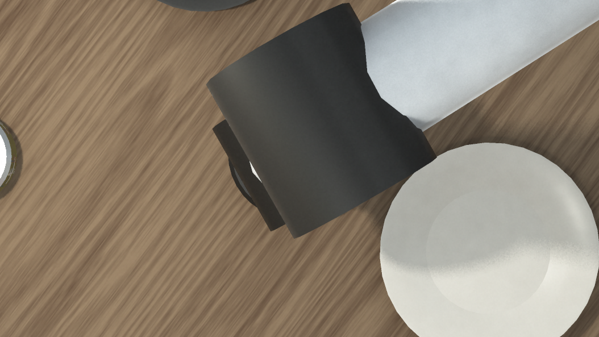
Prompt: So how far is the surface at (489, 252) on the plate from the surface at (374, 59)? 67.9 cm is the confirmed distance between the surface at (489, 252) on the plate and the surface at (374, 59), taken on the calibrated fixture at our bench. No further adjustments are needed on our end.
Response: 67.9 cm.

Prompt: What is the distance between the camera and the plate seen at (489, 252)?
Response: 151.5 cm.

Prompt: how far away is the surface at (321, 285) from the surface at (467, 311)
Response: 14.1 cm.

